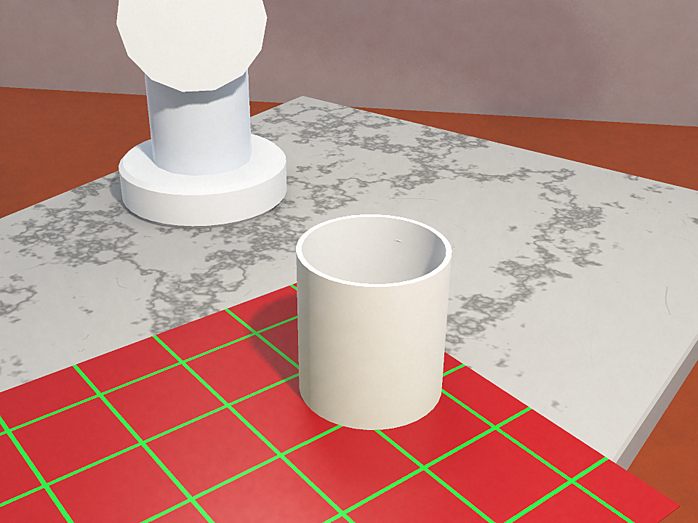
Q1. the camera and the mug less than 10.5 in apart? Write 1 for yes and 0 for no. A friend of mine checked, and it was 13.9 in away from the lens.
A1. 0

